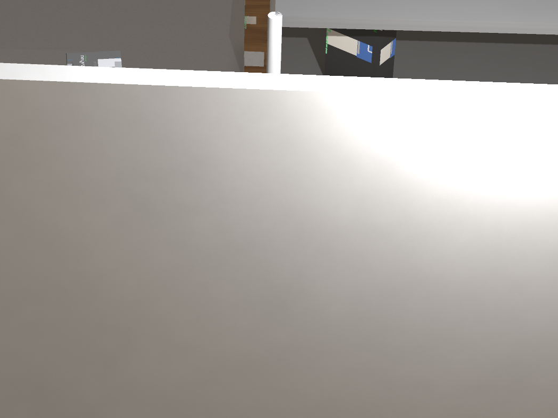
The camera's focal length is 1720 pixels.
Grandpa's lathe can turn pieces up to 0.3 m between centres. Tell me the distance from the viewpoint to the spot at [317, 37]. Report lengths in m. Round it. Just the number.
1.9
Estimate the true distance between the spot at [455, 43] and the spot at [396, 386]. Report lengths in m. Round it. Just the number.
0.6
